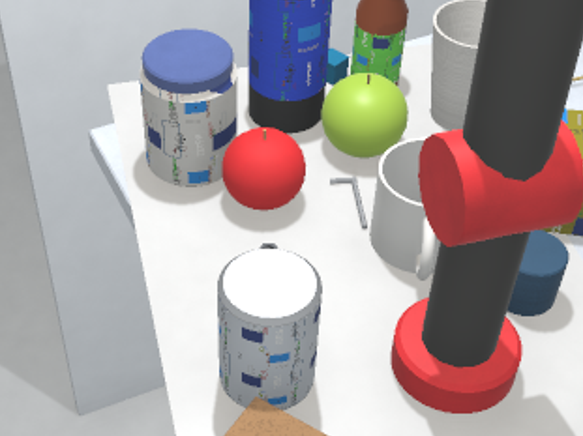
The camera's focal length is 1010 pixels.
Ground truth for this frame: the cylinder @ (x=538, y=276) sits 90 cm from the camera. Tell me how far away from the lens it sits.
The camera is 90 cm from the cylinder @ (x=538, y=276).
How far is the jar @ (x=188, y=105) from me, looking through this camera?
Depth: 97 cm.
